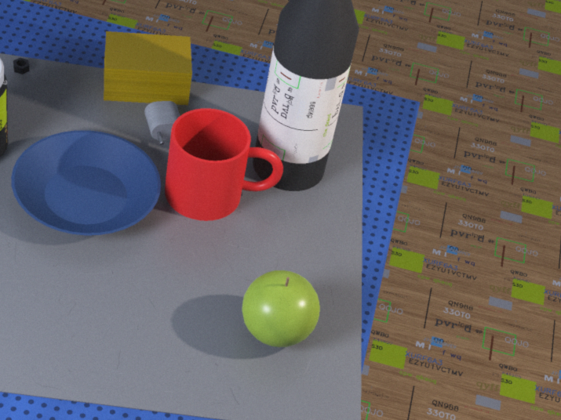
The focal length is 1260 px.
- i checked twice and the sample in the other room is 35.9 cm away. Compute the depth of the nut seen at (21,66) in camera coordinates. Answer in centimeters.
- approx. 135.3 cm
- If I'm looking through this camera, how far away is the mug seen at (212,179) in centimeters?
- approx. 120.6 cm
